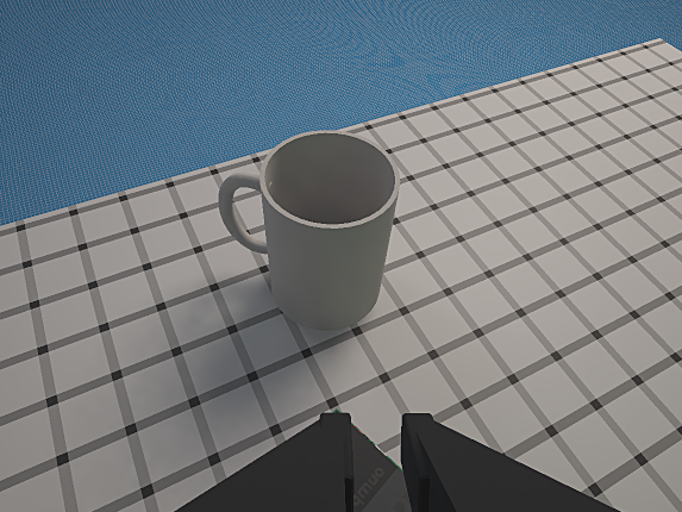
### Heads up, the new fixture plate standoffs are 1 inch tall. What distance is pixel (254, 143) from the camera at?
55.4 inches

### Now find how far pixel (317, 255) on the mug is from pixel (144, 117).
52.3 inches

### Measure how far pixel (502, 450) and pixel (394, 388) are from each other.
3.1 inches

